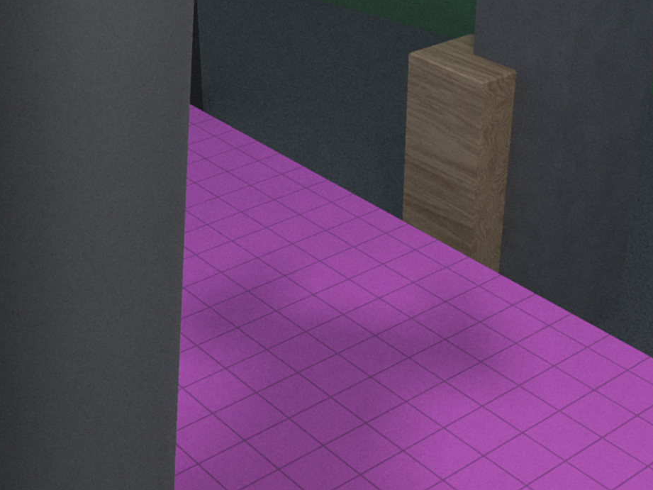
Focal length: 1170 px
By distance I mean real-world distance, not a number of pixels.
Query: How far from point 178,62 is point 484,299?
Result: approximately 25.4 in
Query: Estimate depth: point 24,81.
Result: approximately 9.1 in
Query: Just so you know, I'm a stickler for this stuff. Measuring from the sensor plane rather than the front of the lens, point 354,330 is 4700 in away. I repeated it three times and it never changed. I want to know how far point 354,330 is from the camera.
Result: I think there's been a mix-up: it looks like 33 in, not 4700 in.
